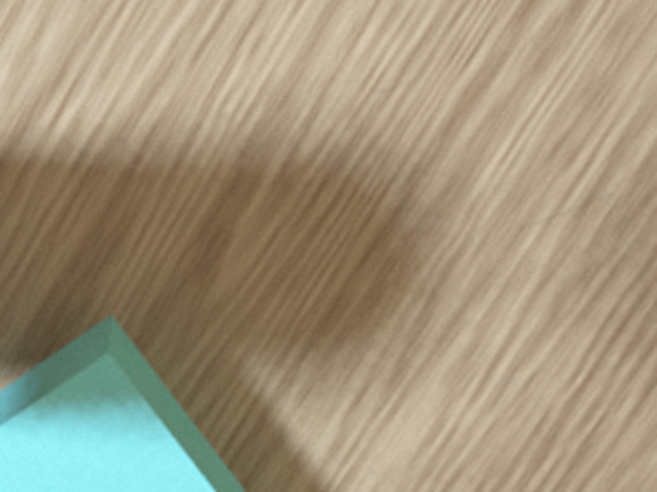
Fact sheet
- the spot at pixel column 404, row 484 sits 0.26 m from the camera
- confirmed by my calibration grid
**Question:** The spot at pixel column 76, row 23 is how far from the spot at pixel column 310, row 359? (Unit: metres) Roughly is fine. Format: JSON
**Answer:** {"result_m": 0.07}

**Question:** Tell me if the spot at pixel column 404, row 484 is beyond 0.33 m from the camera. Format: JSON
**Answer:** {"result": false}

